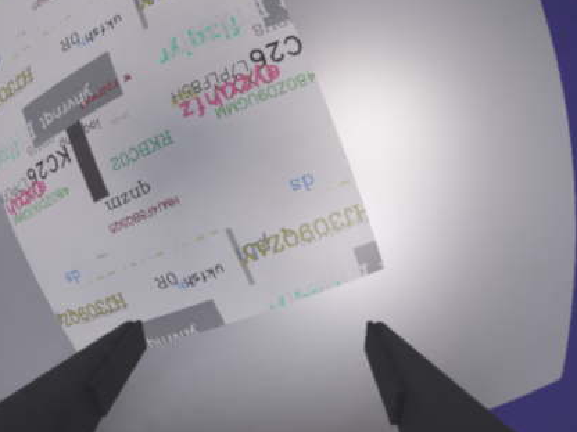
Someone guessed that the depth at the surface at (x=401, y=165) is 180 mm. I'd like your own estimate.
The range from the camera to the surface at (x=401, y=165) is 183 mm.
